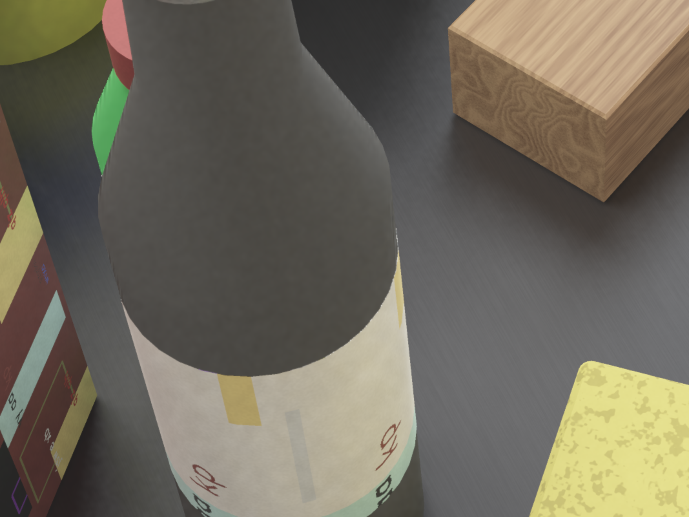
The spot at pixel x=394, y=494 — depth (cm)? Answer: I'd say 53 centimetres.
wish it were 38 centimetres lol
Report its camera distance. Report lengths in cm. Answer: I'd estimate 53 centimetres.
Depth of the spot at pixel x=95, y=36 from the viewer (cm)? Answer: About 66 centimetres.
